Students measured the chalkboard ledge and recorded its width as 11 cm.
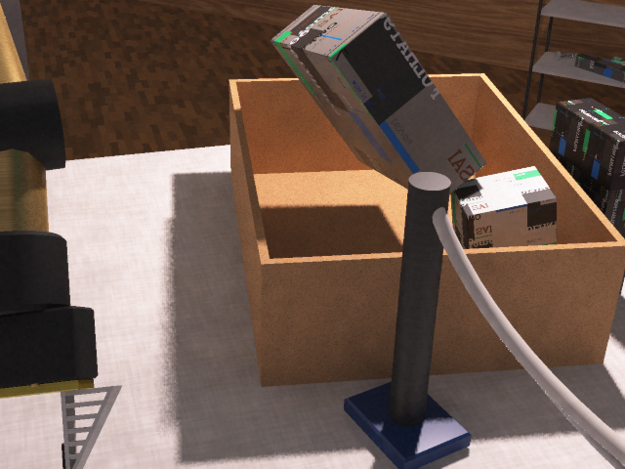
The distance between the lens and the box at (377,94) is 78 cm.
